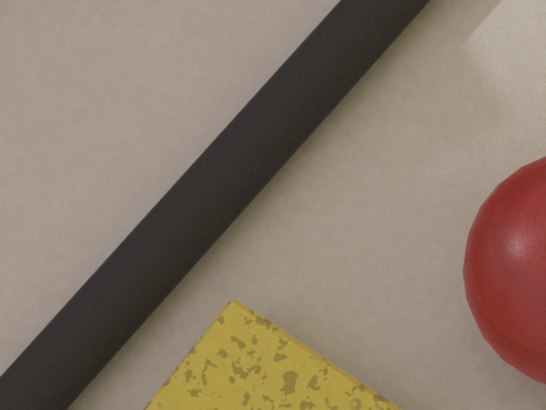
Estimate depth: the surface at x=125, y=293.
roughly 582mm
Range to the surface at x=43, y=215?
roughly 633mm
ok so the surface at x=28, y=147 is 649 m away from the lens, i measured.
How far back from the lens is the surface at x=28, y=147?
Roughly 649mm. The 649 m figure must have the wrong number or unit.
